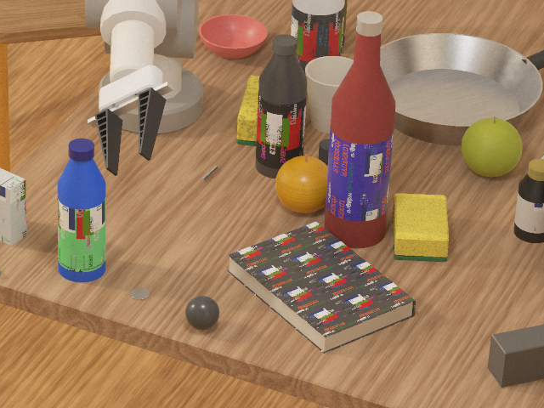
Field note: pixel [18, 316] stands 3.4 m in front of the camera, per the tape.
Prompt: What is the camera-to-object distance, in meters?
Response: 3.4

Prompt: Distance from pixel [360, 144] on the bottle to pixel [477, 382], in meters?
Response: 0.27

